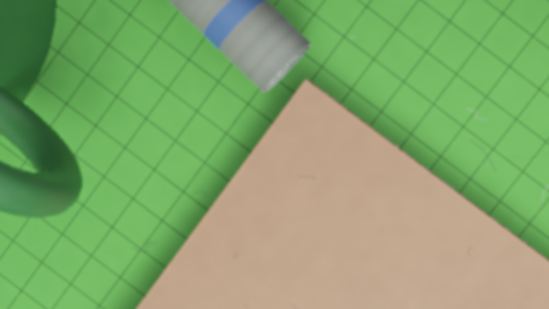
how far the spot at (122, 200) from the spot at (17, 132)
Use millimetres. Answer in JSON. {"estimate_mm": 38}
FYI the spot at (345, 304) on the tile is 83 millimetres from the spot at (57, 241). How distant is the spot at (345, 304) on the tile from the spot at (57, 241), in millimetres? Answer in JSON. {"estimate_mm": 83}
